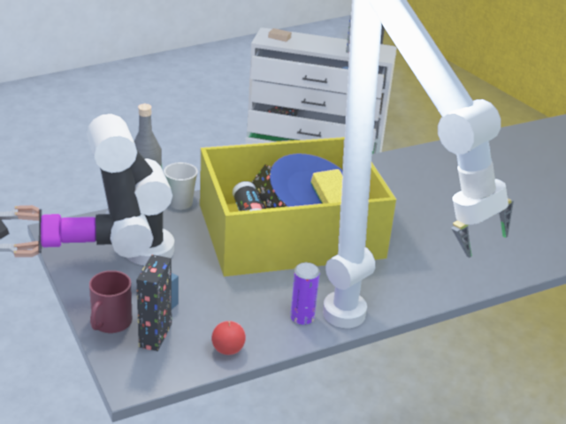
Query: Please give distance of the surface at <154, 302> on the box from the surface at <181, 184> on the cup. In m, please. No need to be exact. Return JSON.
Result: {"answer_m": 0.5}
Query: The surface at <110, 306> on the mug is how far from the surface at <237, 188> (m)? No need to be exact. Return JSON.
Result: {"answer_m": 0.5}
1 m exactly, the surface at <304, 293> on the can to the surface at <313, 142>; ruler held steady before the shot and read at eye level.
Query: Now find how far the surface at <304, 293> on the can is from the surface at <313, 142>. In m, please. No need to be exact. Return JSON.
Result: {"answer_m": 1}
